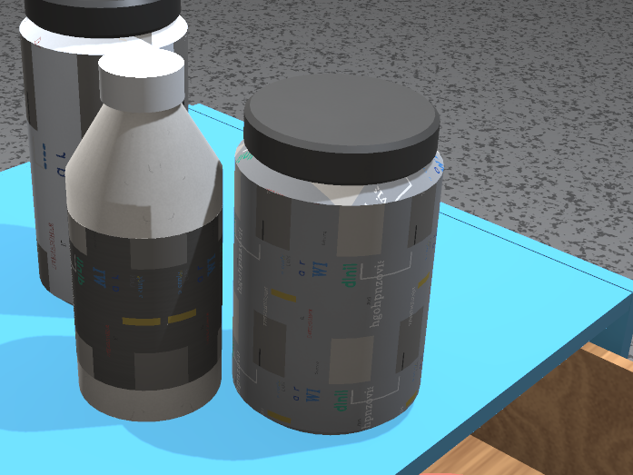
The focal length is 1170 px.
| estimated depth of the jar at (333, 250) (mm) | 406 |
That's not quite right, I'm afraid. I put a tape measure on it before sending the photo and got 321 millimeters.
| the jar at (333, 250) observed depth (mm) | 321 |
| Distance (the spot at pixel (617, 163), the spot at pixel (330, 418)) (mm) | 1407 |
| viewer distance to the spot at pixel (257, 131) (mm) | 320 |
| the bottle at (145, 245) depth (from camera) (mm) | 329 |
